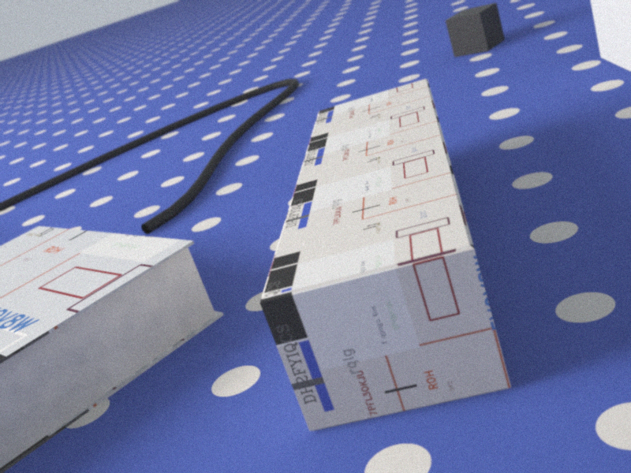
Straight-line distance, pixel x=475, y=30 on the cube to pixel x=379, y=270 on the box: 15.7 inches.
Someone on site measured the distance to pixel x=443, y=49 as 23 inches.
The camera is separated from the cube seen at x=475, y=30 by 20.6 inches.
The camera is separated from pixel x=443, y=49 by 23 inches.
